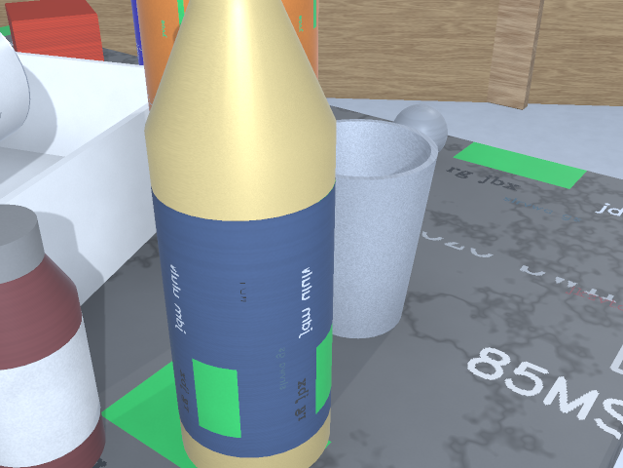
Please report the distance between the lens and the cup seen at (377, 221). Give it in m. 0.298 meters
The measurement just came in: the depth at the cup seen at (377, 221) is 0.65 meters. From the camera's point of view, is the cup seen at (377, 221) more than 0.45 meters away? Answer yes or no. yes
